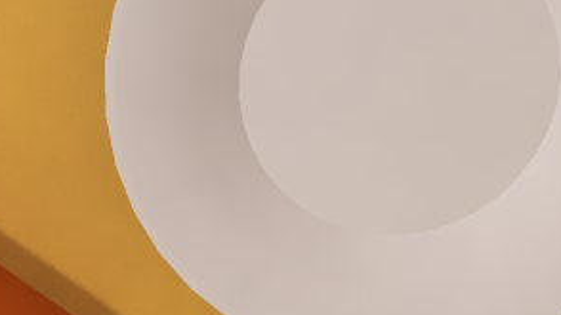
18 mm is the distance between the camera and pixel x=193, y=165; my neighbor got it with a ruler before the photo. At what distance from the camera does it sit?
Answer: That 18 mm doesn't fit this picture. I'd estimate 18.2 cm.
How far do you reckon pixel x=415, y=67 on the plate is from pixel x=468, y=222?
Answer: 4.3 cm
